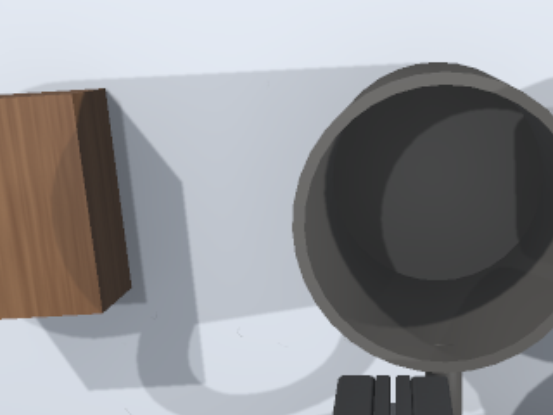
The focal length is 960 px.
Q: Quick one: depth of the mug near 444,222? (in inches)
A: 12.5 in, roughly.
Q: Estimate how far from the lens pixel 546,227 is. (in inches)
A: Somewhere near 11.3 in.
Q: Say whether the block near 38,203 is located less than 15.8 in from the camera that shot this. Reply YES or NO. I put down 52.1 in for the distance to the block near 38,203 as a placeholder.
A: YES
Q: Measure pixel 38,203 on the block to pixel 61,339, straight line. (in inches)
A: It's about 2.5 in.
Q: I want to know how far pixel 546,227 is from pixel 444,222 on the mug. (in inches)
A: Around 1.6 in.
